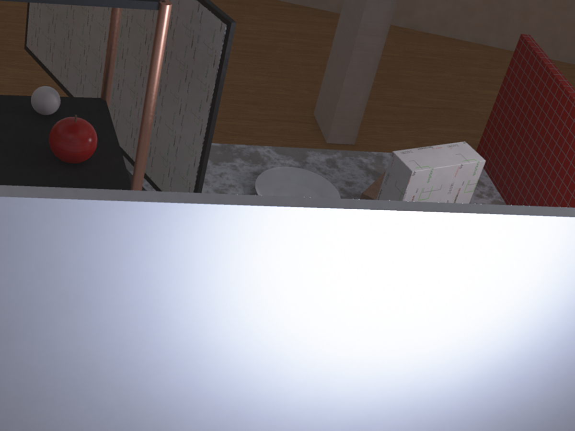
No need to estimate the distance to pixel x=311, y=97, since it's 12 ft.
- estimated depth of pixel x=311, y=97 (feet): 12
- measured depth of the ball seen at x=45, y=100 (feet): 4.6
